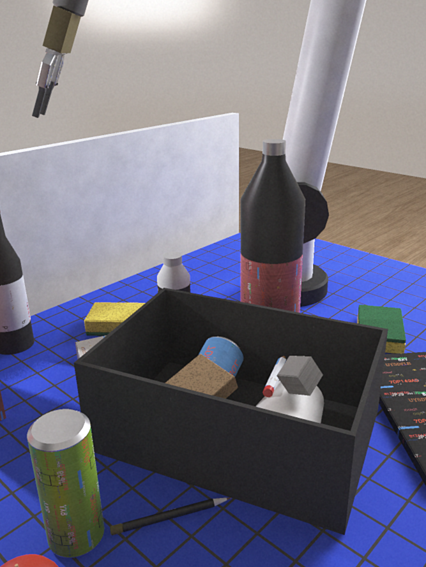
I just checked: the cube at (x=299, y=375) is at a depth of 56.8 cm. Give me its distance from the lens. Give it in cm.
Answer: It's 56.8 cm, as stated.
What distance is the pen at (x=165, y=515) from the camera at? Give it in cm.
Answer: 54.9 cm from the camera.
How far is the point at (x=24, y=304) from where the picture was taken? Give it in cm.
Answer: It's 82.4 cm away.
